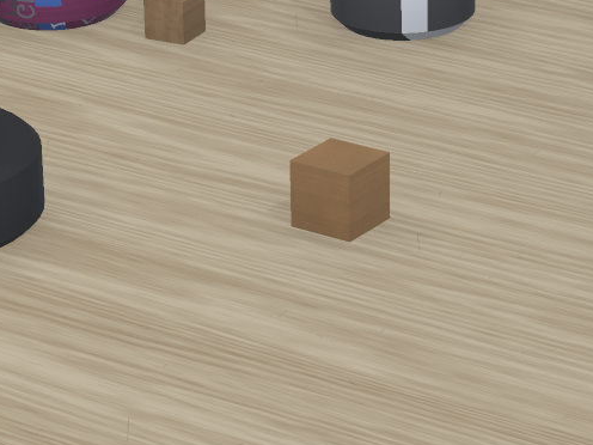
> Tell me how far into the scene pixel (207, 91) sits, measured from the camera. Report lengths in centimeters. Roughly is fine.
About 137 centimetres
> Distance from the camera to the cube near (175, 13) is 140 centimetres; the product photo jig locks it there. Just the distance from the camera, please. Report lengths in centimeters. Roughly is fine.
140 centimetres
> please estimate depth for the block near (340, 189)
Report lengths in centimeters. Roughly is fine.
About 118 centimetres
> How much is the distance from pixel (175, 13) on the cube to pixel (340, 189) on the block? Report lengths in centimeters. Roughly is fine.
About 25 centimetres
